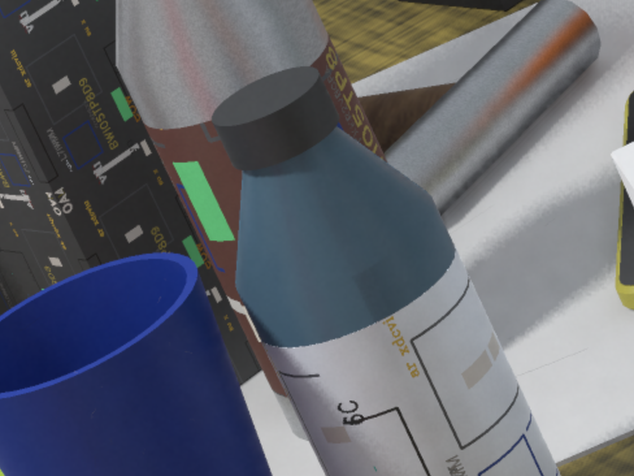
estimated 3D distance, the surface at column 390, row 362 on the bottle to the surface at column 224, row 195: 0.15 m
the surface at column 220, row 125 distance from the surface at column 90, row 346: 0.08 m
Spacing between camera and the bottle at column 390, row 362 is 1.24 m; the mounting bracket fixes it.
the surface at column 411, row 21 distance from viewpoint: 1.72 m
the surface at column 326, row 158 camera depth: 1.24 m
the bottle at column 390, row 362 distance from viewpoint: 1.24 m
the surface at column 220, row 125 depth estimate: 1.24 m
